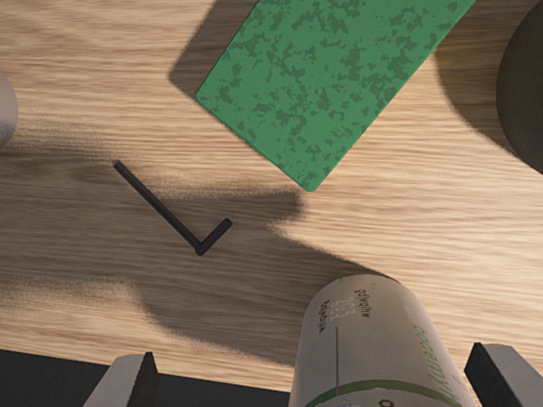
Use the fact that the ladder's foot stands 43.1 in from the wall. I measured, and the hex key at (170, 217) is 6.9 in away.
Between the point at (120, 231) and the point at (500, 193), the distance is 7.1 in.
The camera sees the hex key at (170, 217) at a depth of 6.9 in.
